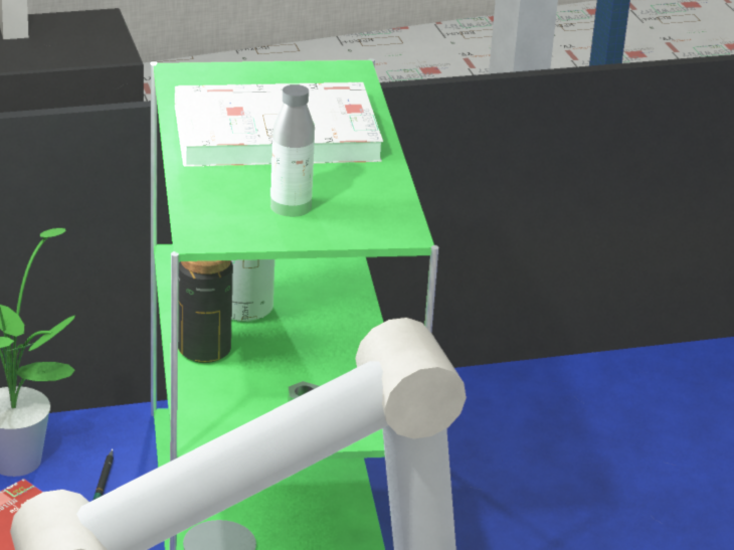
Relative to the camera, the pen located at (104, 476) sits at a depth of 8.9ft.
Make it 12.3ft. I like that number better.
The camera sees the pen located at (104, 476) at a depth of 8.9ft.
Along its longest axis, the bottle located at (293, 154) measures 0.5ft.
